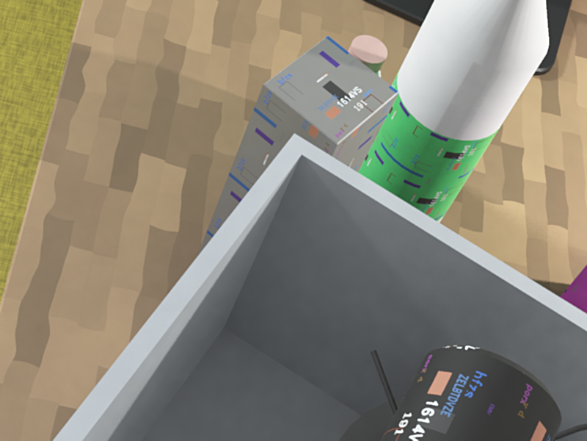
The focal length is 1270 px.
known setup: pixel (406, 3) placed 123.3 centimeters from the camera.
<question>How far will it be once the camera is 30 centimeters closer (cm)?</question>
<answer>93.3 centimeters.</answer>
